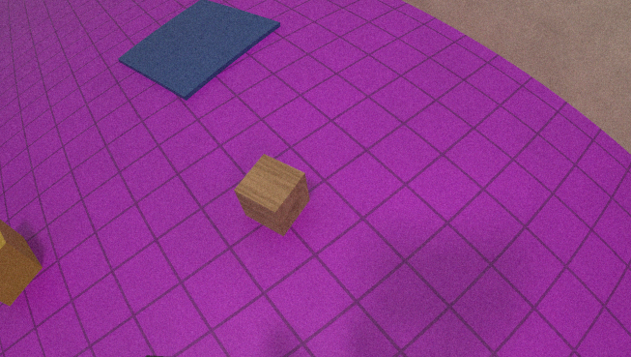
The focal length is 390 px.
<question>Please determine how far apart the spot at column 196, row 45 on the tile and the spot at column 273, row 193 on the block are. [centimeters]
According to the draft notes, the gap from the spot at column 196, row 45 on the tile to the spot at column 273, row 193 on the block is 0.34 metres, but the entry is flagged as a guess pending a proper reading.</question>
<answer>18.6 centimeters.</answer>
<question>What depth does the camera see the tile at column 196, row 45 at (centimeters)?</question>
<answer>30.9 centimeters.</answer>
